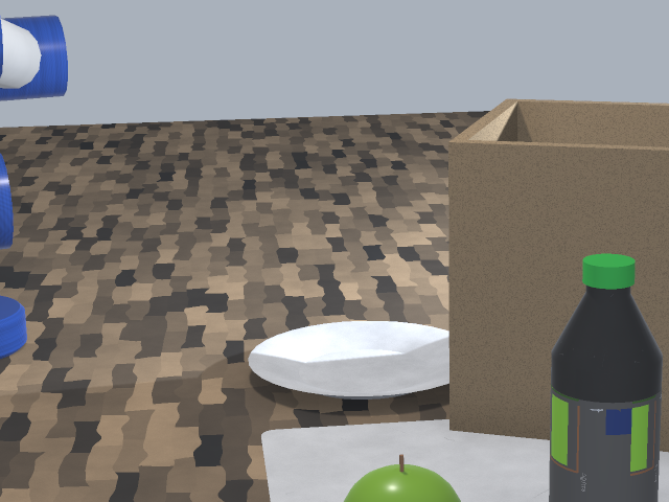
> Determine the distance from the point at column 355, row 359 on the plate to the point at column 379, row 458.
About 210 mm apart.
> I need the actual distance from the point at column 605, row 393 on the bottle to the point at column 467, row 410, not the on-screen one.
I get 266 mm.
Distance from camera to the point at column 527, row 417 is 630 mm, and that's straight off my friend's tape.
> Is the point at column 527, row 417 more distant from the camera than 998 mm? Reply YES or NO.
NO
